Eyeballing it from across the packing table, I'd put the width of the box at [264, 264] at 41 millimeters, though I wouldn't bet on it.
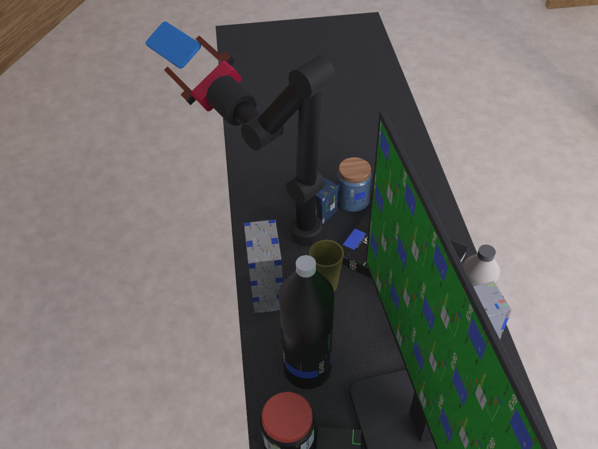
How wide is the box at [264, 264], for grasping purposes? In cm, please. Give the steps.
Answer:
Depth ≈ 115.6 cm
Edge pixels: (248, 268), (281, 264)
Size in the image = sqrt((281 - 248)^2 + (268 - 264)^2) = 33 px
Focal length ≈ 640 px
Physical size = depth * size in the image / focal length = 115.6 * 33 / 640 = 6.0 cm
